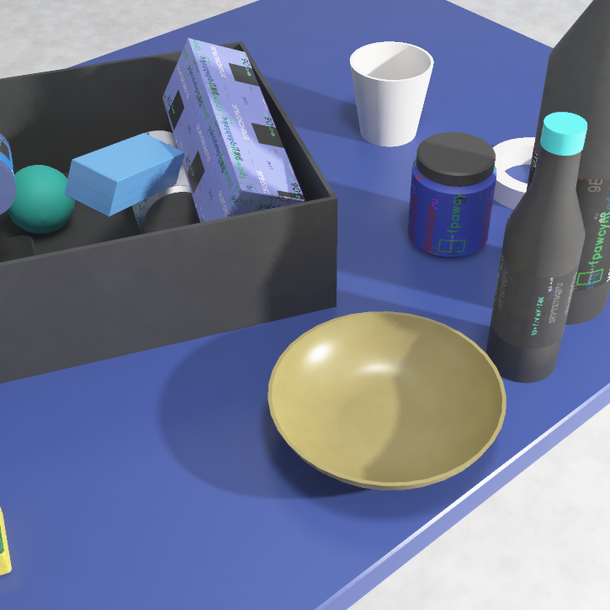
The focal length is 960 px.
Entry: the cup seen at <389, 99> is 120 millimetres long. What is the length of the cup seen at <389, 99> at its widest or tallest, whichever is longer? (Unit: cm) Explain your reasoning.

Real size ≈ 12.0 cm, as given
There's nothing to calculate: the length is 12.0 cm.
